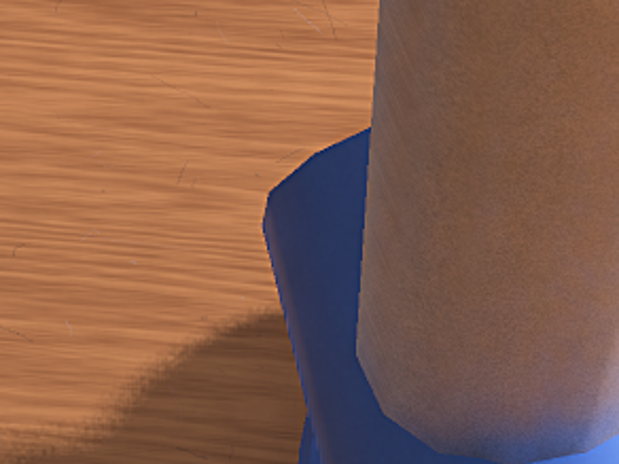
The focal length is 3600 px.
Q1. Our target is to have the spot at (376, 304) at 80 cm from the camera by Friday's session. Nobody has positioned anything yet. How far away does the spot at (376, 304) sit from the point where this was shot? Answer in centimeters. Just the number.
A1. 85.3

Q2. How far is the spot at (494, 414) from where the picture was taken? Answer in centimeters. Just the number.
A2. 85.4

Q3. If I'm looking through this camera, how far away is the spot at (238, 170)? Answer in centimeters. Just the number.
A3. 111.8

